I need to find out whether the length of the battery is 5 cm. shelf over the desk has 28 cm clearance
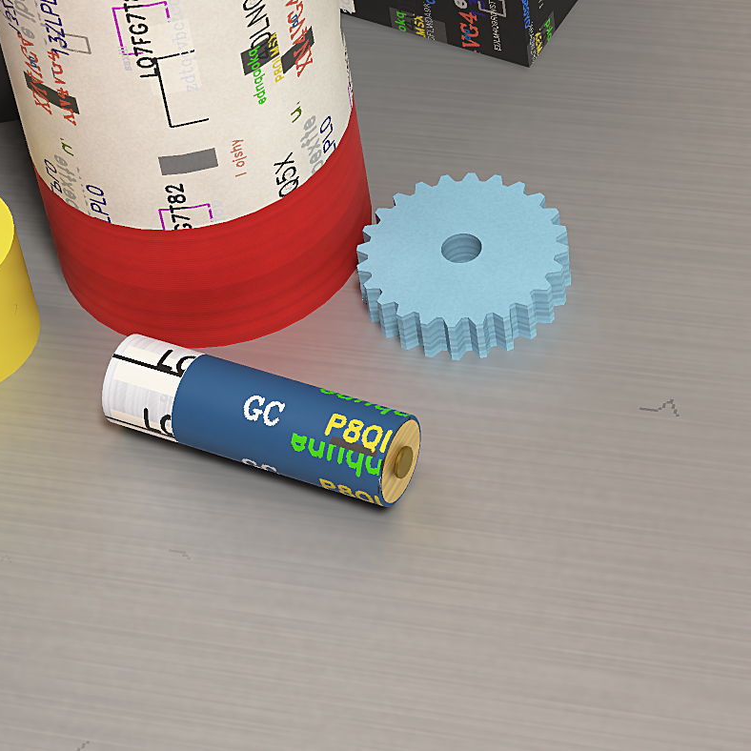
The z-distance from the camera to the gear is 76 cm.
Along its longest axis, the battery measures 7 cm.
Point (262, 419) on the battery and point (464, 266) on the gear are 7 cm apart.
